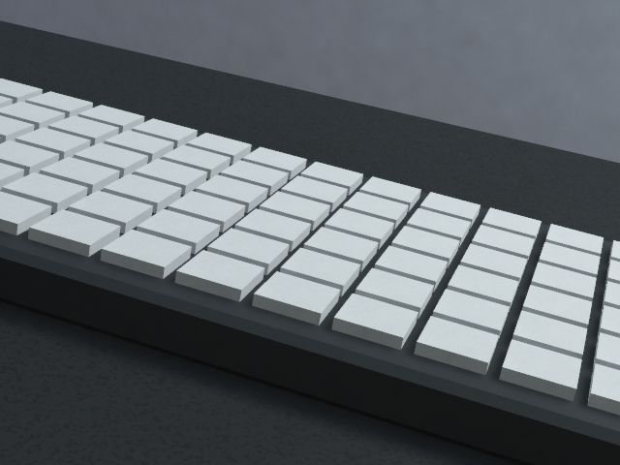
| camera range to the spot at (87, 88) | 45.6 cm |
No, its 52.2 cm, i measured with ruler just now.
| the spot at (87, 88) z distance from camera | 52.2 cm |
